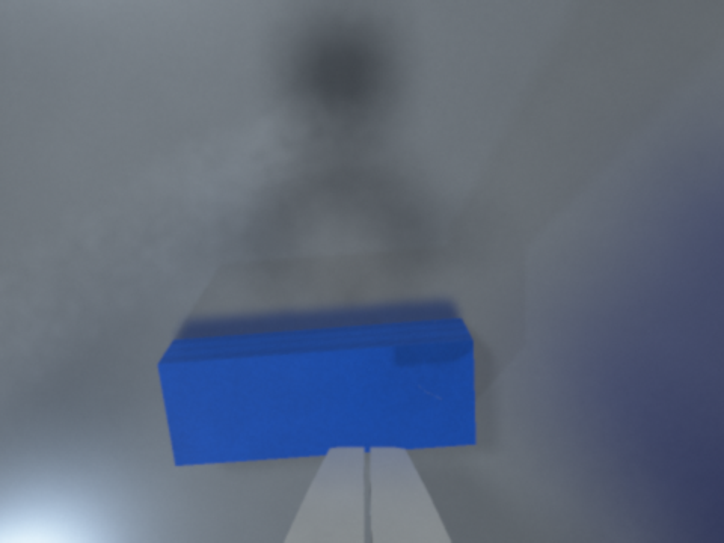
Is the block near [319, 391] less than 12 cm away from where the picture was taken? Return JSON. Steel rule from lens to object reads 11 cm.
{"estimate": true}
